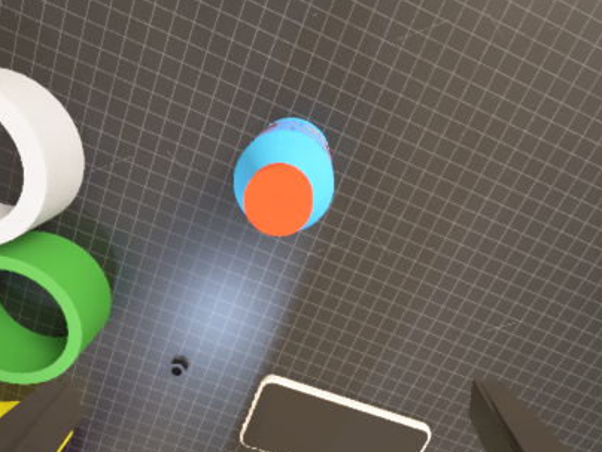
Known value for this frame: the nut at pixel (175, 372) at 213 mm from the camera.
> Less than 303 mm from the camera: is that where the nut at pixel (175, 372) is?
Yes.
